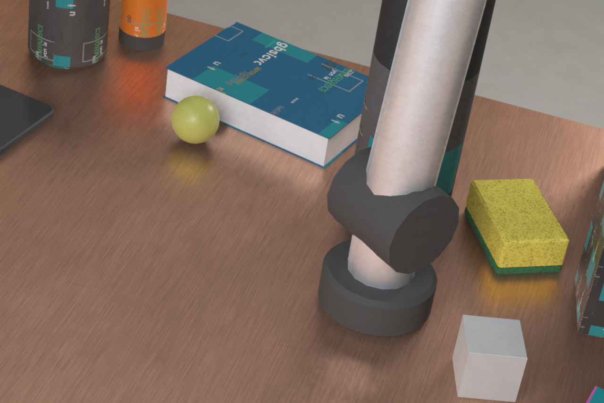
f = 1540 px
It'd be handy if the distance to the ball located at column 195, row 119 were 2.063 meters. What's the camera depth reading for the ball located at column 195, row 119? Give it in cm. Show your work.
Real size: about 4.2 cm
Edges: (171, 119), (219, 119)
Size in the image = 219 - 171 = 48 px
Distance = focal length * real size / size in the image = 1540 * 4.2 / 48 = 134.8 cm
